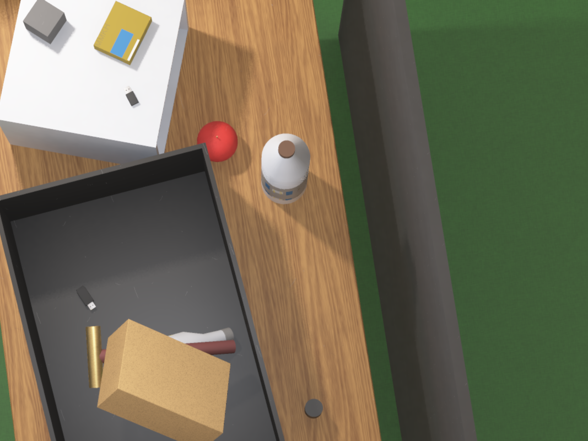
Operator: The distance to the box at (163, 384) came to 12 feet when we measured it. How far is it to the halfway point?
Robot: 6 feet
